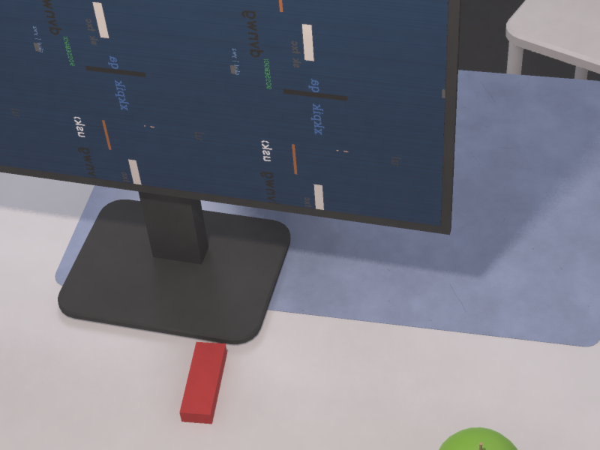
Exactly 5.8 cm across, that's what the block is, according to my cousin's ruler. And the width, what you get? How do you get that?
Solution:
Real span = 5.8 cm (your figure)
There's nothing to calculate: the width is 5.8 cm.
